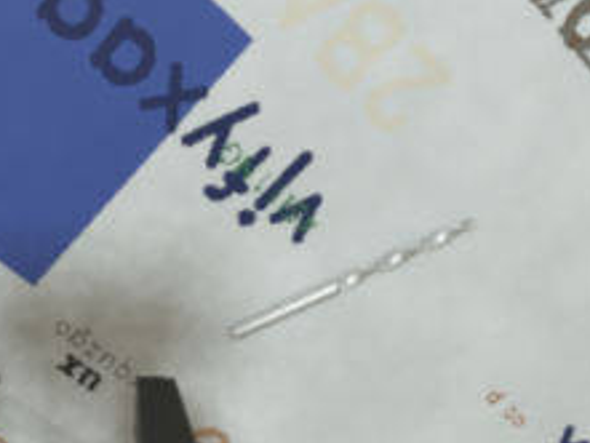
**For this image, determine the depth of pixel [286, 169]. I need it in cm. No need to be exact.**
22

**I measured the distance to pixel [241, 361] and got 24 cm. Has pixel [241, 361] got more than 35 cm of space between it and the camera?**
No

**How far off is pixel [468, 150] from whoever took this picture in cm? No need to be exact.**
23

